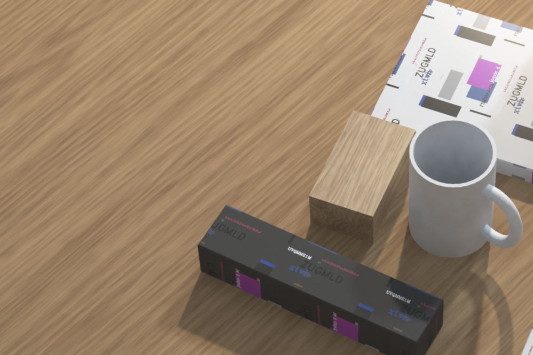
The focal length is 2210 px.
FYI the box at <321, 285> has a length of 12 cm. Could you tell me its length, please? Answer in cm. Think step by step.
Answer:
Physical size = 12.0 cm (from the question)
There's nothing to calculate: the length is 12.0 cm.
